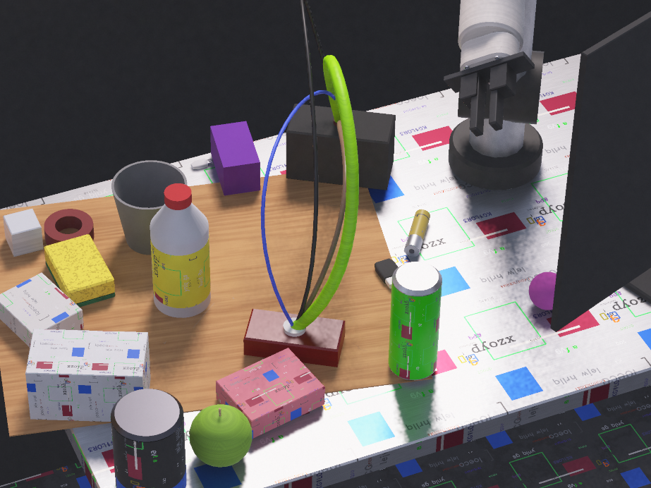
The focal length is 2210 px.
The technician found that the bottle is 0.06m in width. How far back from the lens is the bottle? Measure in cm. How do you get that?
True size ≈ 6.0 cm (as stated)
Edges: (151, 251), (208, 249)
Size in the image = √((208 − 151)² + (251 − 249)²) = 57 px
Depth = focal length × true size / size in the image = 2210 × 6.0 / 57 = 232.6 cm
